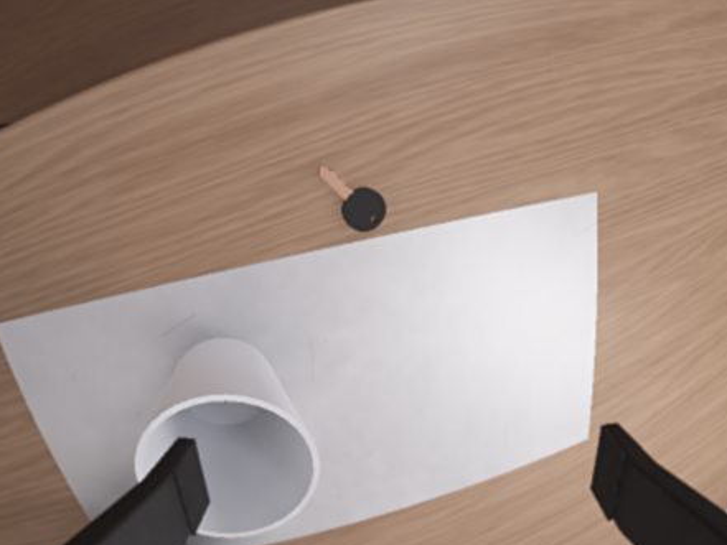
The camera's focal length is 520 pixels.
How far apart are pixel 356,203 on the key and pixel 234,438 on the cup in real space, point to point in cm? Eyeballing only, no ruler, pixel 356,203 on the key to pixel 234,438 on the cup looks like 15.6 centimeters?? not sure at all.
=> 16.5 cm
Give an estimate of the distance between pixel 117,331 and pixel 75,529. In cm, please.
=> 18 cm
